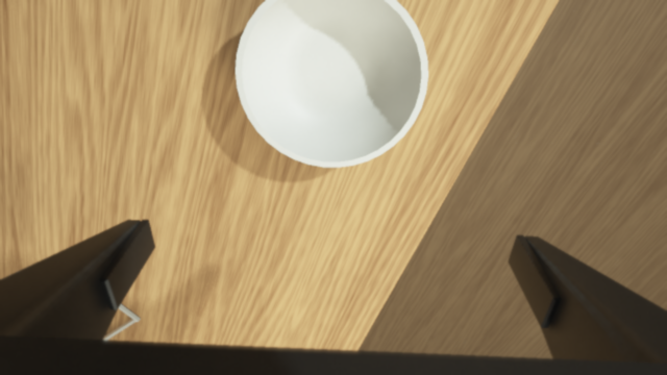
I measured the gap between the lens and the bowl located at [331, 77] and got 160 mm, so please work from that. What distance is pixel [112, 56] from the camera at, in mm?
162

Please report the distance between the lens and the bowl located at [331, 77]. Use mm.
160

